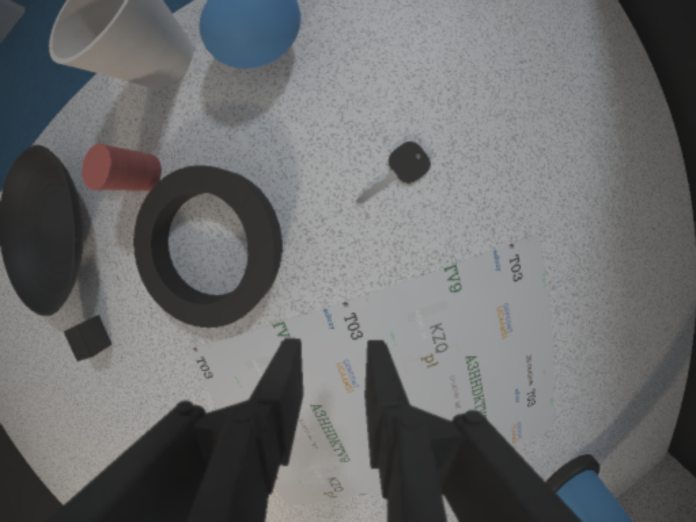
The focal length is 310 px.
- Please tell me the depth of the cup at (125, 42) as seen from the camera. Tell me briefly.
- The distance from the camera to the cup at (125, 42) is 4.3in.
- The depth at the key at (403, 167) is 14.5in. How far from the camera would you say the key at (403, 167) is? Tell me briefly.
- Along the camera's viewing axis, the key at (403, 167) is 14.5in out.
